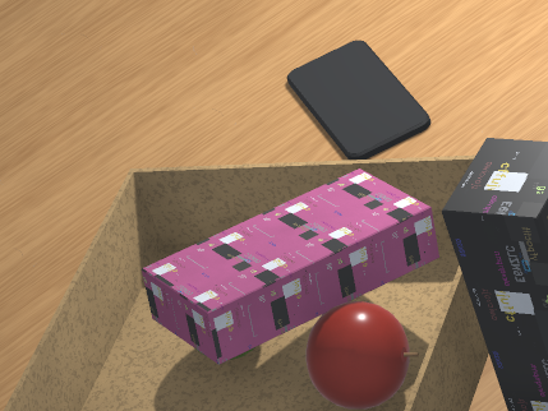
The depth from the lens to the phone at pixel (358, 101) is 2.15 metres.
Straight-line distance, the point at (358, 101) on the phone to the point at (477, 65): 0.1 metres.
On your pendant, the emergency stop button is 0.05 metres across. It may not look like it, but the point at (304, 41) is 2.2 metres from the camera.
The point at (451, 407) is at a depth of 1.77 metres.
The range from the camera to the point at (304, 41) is 2.2 metres.
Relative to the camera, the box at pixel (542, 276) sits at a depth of 1.68 metres.
